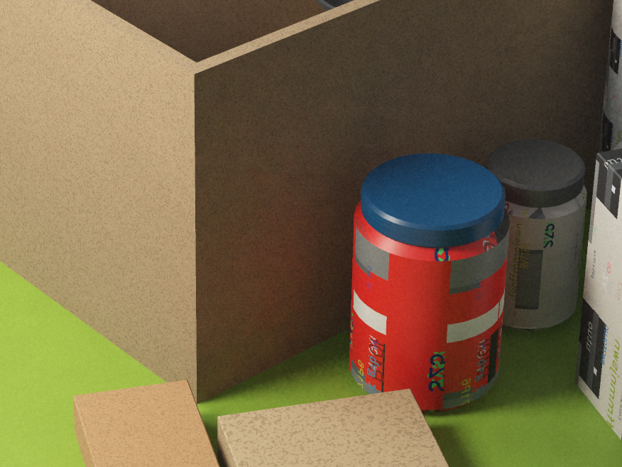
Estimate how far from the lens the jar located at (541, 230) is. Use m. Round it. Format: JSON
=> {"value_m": 1.4}
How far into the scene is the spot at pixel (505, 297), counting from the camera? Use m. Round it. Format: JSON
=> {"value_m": 1.5}
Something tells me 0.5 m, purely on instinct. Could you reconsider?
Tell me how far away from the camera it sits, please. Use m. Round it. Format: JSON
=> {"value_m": 1.5}
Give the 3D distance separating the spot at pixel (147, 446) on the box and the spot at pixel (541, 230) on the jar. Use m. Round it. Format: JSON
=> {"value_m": 0.3}
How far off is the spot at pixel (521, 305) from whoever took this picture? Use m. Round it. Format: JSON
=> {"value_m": 1.5}
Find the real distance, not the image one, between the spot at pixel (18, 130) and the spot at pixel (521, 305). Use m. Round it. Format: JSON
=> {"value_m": 0.3}
